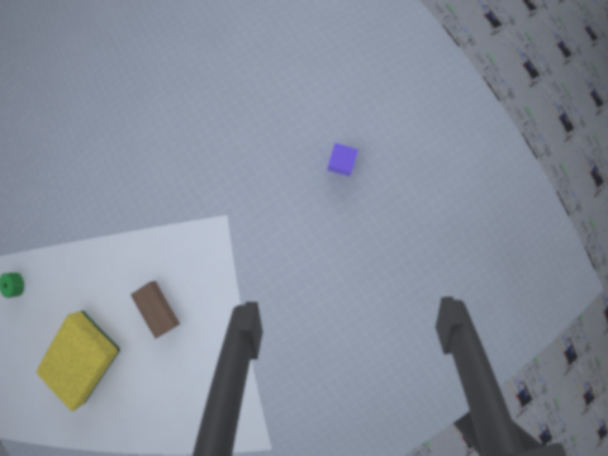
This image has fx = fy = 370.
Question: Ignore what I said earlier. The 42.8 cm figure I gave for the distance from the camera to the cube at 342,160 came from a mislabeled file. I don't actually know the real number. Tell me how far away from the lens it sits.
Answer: 34.3 cm.

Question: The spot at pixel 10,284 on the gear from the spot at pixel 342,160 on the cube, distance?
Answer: 40.4 cm.

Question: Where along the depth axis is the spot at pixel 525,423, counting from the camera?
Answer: 123.9 cm.

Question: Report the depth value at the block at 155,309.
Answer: 34.5 cm.

